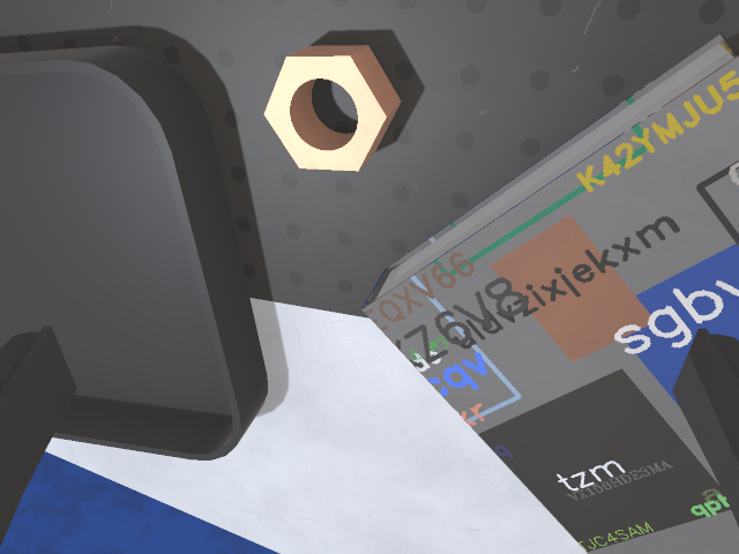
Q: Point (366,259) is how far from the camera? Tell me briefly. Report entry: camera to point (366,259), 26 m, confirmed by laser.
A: Roughly 25.9 centimeters. The 26 m figure must have the wrong number or unit.
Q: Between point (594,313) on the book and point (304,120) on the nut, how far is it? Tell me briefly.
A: Just about 12 centimeters.
